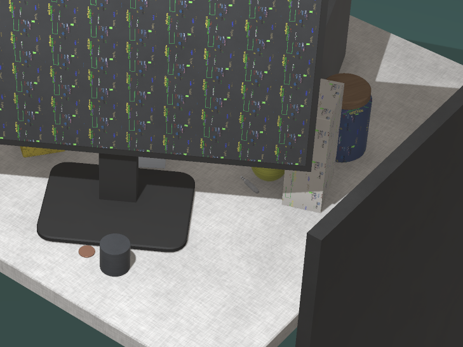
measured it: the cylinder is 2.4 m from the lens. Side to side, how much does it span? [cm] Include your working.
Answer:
Depth = 240.0 cm (from the question)
Endpoints: (100, 255), (129, 255)
Apparent span = 129 - 100 = 29 px
Focal length ≈ 1650 px
Physical span = depth · apparent span / focal length = 240.0 · 29 / 1650 = 4.2 cm
